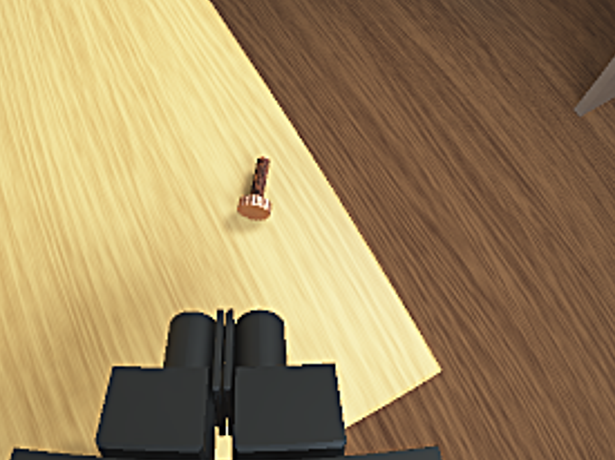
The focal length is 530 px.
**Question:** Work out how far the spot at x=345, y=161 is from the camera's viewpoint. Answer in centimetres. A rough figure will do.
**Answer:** about 131 cm

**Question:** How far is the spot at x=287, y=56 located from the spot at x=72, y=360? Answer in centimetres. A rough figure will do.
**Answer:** about 134 cm

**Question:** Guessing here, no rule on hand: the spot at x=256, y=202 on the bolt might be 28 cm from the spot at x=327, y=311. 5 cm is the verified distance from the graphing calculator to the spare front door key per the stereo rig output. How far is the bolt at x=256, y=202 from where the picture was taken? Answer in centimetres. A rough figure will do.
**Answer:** about 22 cm

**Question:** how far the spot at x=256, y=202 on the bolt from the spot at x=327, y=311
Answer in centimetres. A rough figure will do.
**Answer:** about 5 cm

